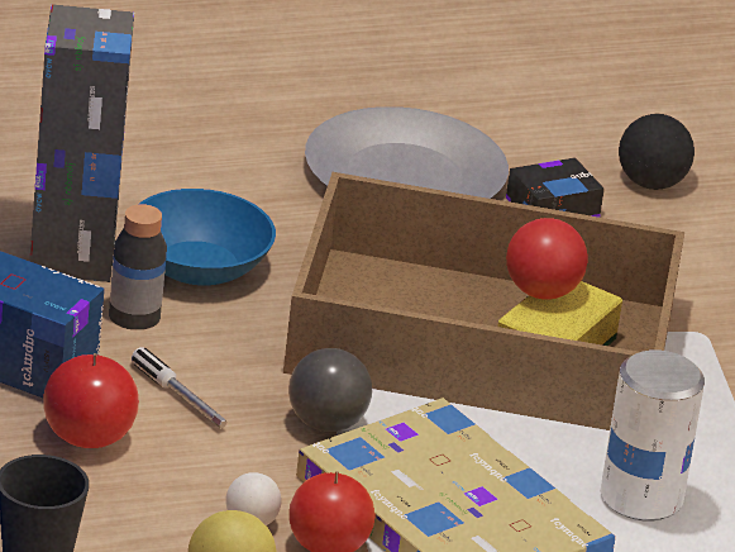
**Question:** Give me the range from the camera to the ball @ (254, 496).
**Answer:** 10.6 ft.

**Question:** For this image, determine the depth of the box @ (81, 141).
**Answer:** 11.3 ft.

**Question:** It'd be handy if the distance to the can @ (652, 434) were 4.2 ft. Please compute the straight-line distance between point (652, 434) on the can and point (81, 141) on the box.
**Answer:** 1.8 ft.

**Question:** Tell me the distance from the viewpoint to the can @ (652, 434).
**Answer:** 10.7 ft.

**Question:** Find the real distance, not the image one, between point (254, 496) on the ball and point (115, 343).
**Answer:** 0.9 ft.

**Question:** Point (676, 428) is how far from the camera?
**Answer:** 10.7 ft.

